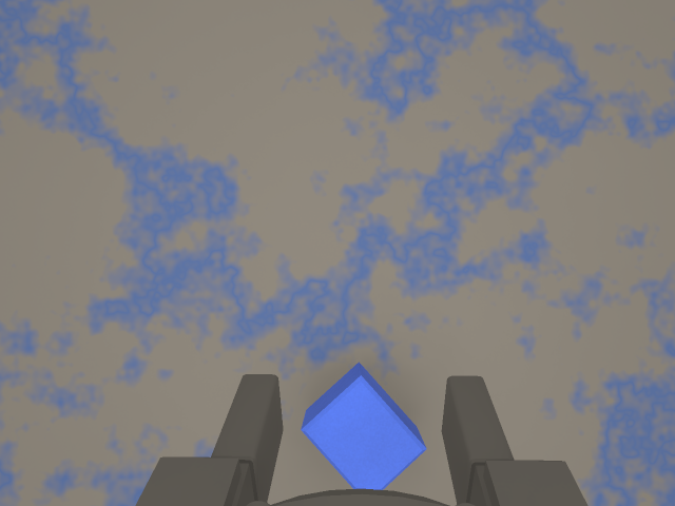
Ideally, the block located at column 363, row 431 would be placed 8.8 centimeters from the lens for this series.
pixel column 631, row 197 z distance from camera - 16.4 centimeters
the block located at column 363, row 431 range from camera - 14.1 centimeters
